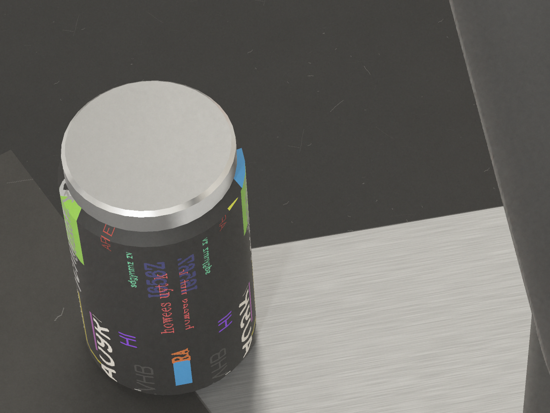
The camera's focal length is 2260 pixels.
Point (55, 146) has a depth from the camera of 245.4cm.
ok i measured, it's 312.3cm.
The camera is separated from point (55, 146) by 312.3cm.
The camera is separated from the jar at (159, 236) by 131.8cm.
